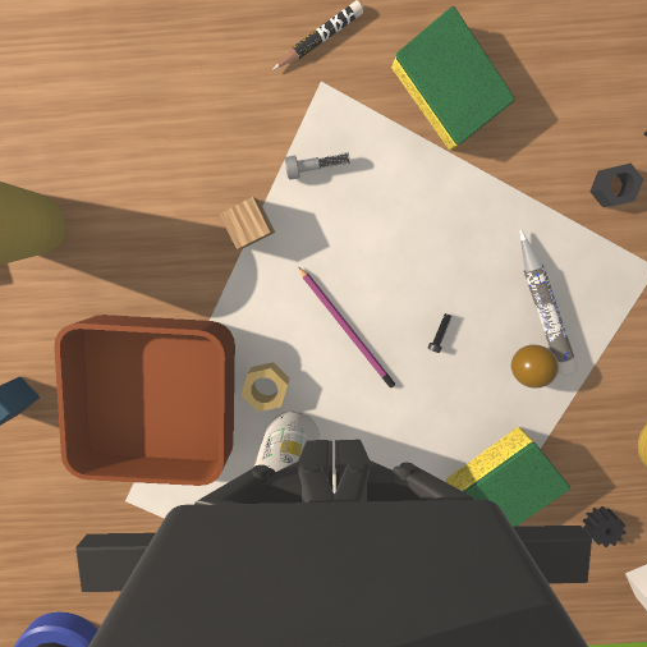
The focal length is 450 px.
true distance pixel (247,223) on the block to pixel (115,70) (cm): 17
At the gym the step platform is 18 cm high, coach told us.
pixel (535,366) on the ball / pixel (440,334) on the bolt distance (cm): 9
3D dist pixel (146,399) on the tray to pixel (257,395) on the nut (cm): 11
